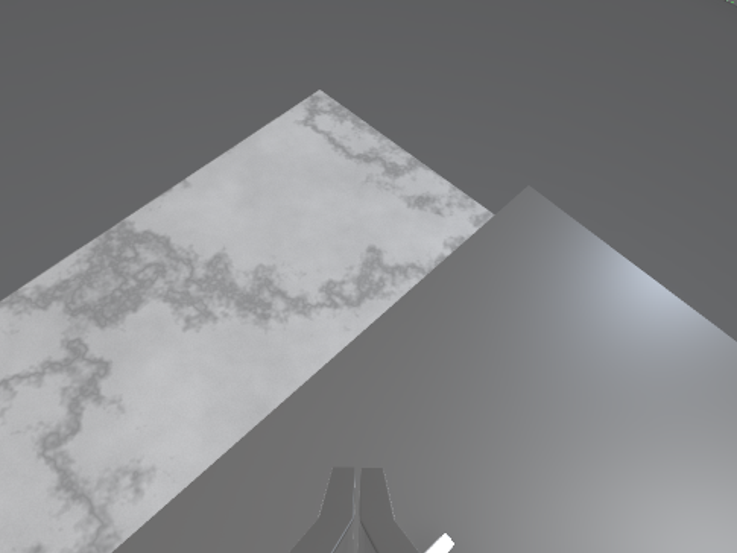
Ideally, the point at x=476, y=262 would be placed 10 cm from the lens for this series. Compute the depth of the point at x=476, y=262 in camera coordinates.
39.3 cm
